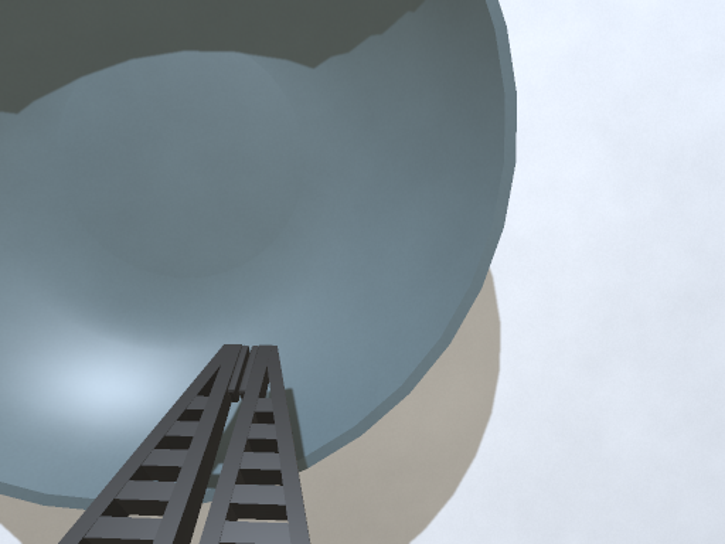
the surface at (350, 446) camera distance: 14.6 centimeters.
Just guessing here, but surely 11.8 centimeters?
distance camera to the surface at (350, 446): 14.6 centimeters.
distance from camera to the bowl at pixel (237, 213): 13.3 centimeters.
